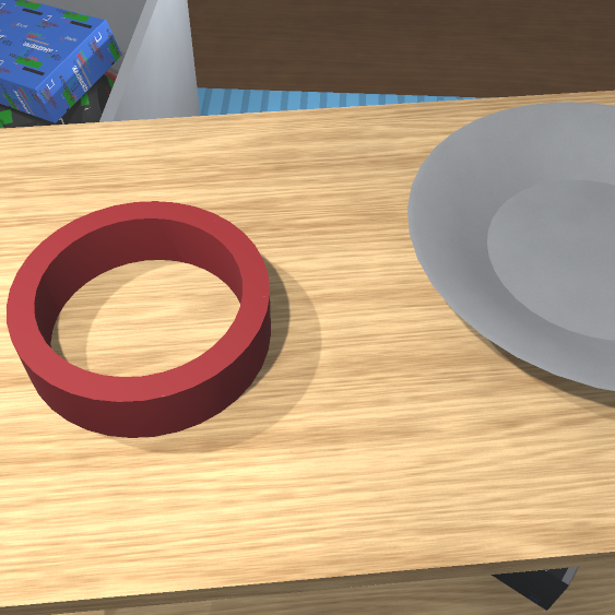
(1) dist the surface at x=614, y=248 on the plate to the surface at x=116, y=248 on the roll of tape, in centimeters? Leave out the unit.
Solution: 20.6
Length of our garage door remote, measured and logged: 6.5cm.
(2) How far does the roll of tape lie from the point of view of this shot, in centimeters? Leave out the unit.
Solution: 30.9
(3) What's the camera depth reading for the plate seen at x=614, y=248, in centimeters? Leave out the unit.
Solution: 31.5
